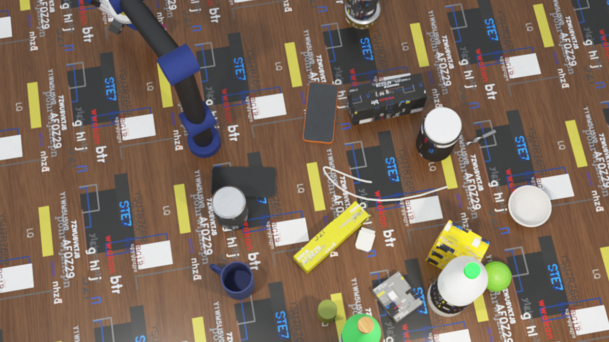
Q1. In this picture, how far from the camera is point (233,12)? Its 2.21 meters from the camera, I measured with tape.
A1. 2.21 meters.

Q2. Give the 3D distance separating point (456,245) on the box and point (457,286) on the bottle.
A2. 0.14 meters

